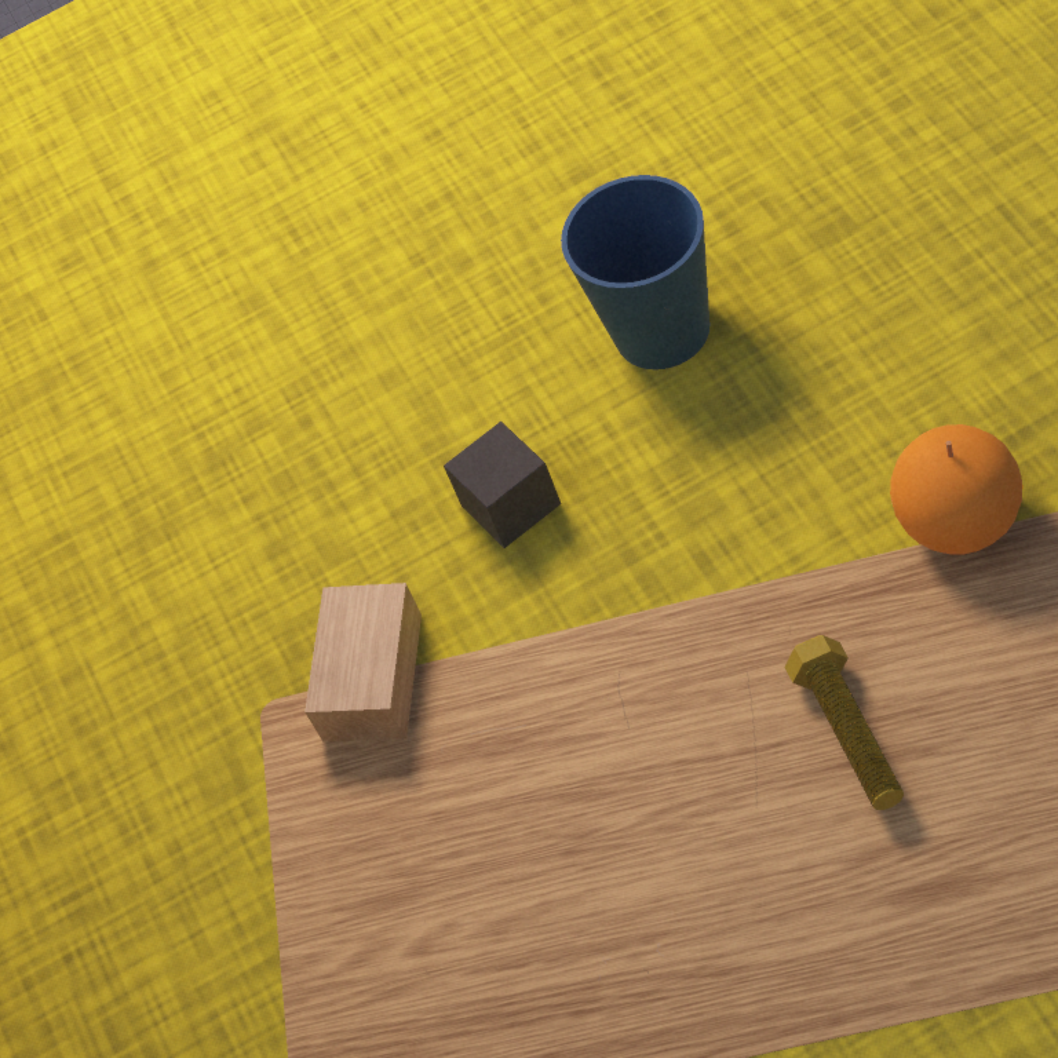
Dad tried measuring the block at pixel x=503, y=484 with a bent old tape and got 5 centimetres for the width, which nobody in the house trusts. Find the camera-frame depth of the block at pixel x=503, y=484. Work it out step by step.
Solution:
Physical size: about 4.7 cm
Opposite edges: (468, 511), (538, 456)
Size in the image = sqrt((538 - 468)^2 + (511 - 456)^2) = 89 px
Focal length: about 2550 px
Distance = focal length * physical size / size in the image = 2550 * 4.7 / 89 = 134.7 cm
